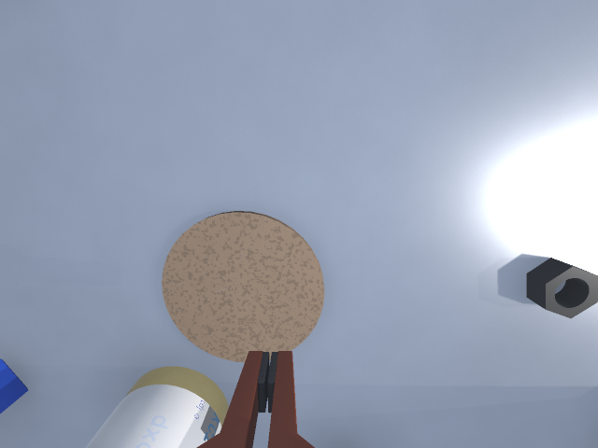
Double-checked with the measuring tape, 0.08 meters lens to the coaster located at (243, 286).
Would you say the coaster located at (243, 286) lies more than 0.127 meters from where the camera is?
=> no
